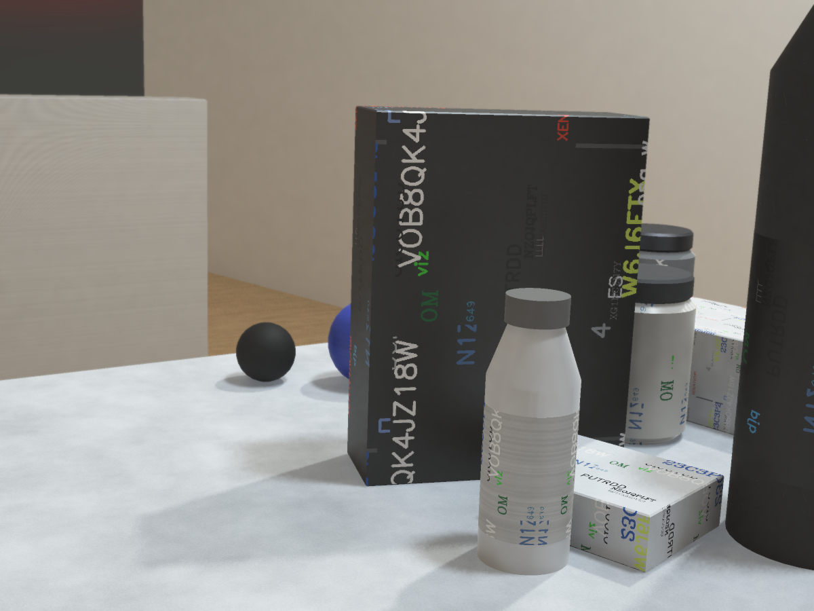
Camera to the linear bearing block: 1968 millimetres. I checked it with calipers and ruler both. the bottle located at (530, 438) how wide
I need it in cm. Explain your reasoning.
Depth ≈ 52.1 cm
Opposite edges: (483, 428), (577, 434)
Apparent size = sqrt((577 - 483)^2 + (434 - 428)^2) = 94 px
Focal length ≈ 1130 px
Physical size = depth * apparent size / focal length = 52.1 * 94 / 1130 = 4.3 cm
